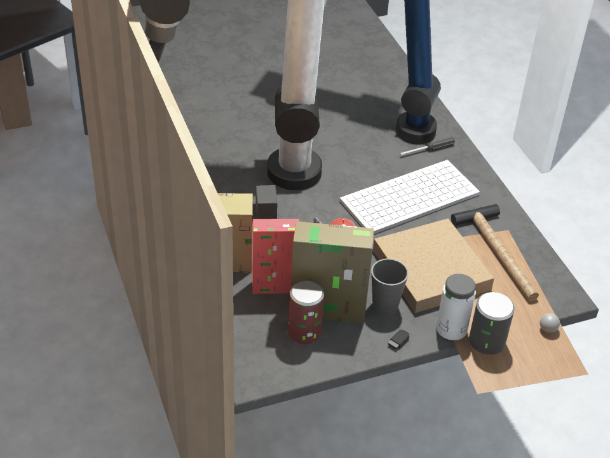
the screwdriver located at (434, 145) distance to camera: 2.55 m
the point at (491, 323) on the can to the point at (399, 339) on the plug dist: 0.19 m
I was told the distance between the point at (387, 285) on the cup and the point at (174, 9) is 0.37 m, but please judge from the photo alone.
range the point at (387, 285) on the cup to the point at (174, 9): 0.69 m
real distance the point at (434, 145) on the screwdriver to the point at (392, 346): 0.65 m
